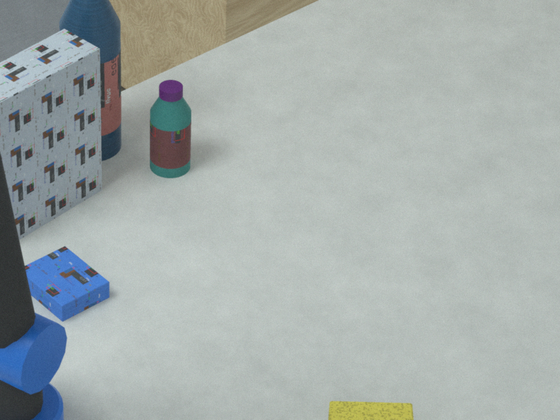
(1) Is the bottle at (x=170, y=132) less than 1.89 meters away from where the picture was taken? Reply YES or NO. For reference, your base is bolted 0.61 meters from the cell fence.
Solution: NO
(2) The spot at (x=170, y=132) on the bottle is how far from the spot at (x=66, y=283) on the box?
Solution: 0.27 meters
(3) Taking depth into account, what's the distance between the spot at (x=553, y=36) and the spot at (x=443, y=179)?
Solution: 0.39 meters
